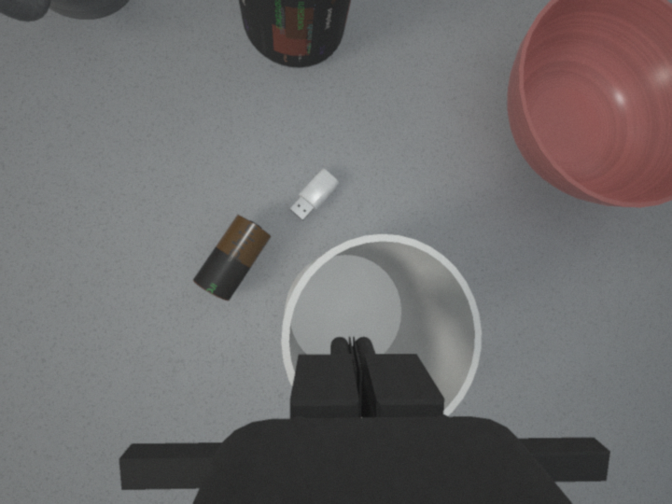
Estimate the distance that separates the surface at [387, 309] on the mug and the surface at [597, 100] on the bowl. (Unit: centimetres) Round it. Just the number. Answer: 25
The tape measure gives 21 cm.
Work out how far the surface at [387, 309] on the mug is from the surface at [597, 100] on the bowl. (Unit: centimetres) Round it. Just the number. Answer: 21
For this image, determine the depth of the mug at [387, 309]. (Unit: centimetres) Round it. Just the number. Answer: 20
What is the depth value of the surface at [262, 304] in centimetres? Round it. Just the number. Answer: 19
